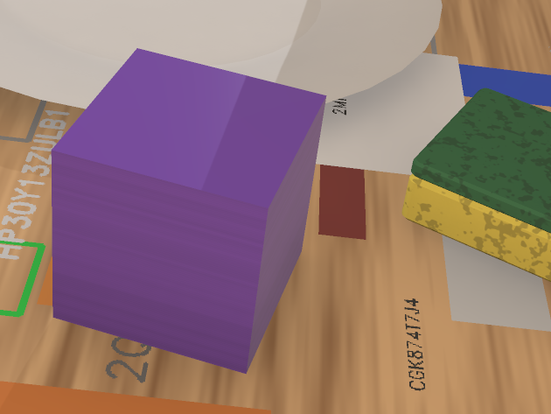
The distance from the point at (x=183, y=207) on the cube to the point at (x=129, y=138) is 3 centimeters.
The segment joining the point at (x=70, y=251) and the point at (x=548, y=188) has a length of 16 centimeters.
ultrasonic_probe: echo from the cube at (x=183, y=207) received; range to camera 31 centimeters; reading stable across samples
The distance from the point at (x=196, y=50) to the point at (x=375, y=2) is 9 centimeters.
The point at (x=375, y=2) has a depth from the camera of 52 centimeters.
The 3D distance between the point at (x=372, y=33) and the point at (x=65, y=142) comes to 21 centimeters.
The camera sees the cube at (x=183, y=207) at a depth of 31 centimeters.
